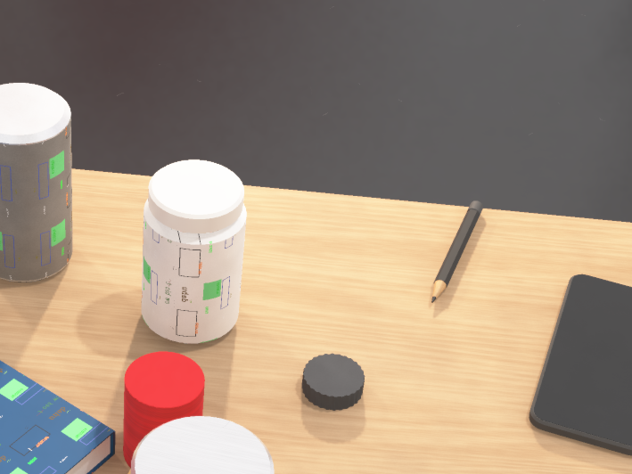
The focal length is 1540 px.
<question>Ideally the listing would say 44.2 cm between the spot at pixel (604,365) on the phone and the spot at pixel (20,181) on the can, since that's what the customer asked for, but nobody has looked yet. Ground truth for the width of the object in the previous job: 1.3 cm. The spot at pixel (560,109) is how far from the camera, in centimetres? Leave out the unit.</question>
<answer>283.4</answer>
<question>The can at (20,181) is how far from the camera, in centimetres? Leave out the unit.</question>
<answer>97.4</answer>
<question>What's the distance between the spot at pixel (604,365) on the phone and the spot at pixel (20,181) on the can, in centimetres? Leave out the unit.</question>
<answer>39.6</answer>
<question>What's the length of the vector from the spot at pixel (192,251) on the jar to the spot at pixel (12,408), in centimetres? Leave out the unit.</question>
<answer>14.4</answer>
